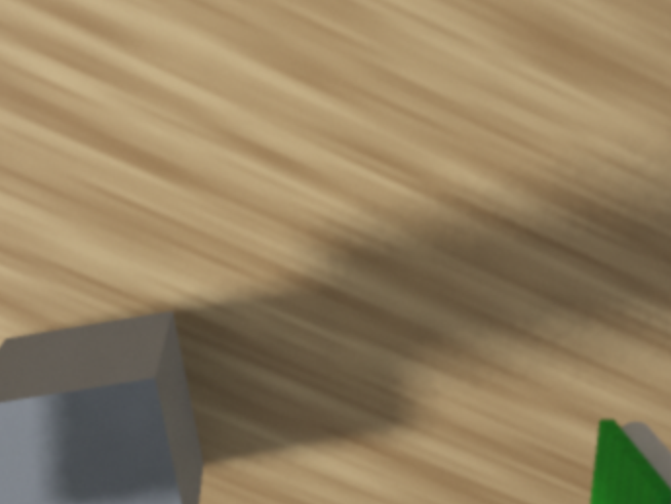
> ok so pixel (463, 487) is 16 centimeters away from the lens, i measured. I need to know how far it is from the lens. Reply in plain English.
I'll go with the given 16 centimeters.
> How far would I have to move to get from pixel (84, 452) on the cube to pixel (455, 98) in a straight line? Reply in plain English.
It comes to 7.5 centimeters.
